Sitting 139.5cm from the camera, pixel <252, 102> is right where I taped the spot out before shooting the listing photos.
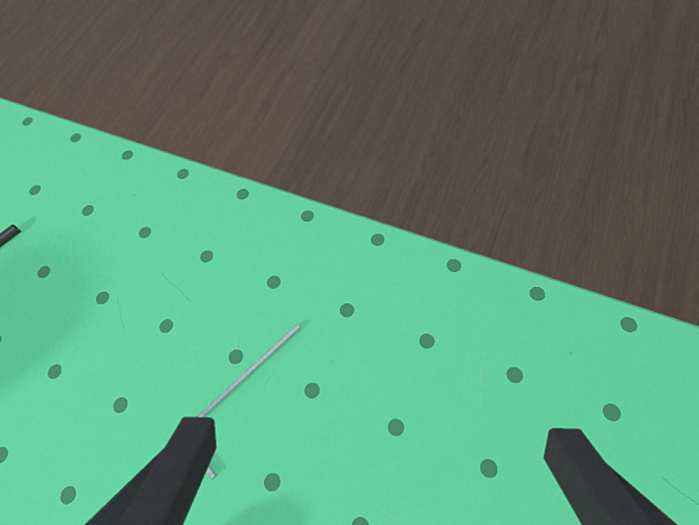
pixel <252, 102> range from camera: 139.5cm
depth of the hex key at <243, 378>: 22.2cm
